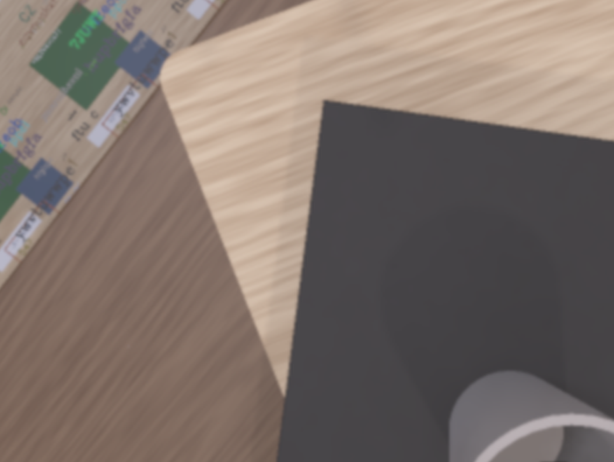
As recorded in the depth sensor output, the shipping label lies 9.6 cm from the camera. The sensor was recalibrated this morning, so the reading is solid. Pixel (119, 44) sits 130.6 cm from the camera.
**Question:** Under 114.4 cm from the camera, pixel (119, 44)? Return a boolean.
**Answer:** False

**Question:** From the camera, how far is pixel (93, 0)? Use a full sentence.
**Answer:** The camera sees pixel (93, 0) at a depth of 130.3 cm.

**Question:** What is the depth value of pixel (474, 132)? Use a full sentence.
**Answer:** The distance from the camera to pixel (474, 132) is 32.2 cm.

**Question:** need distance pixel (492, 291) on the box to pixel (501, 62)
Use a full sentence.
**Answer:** In the real scene, pixel (492, 291) on the box and pixel (501, 62) are separated by 13.5 cm, point to point.

